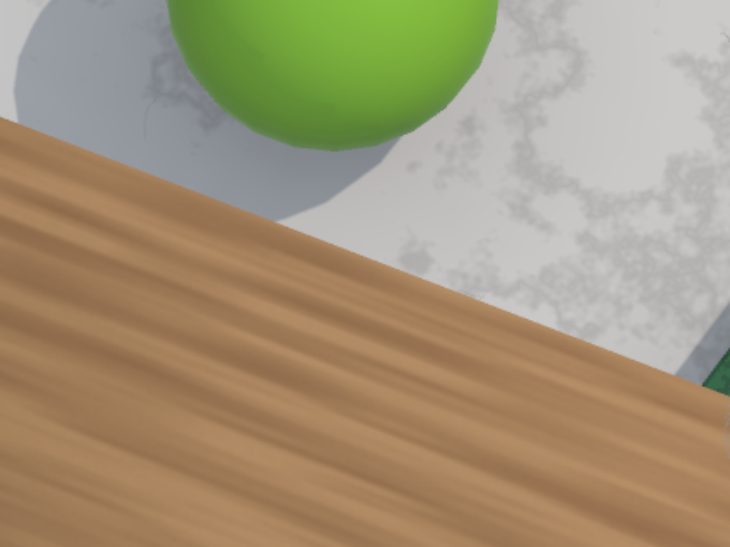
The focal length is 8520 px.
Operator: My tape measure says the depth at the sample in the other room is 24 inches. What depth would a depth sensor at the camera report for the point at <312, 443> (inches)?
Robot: ~38.4 inches
